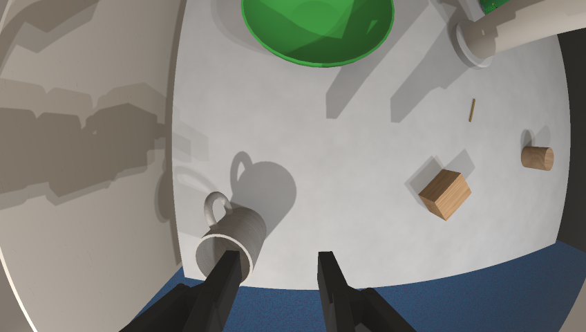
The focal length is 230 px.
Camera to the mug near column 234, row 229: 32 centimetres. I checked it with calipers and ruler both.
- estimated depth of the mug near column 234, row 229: 32 centimetres
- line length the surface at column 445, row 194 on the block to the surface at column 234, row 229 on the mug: 35.9 centimetres
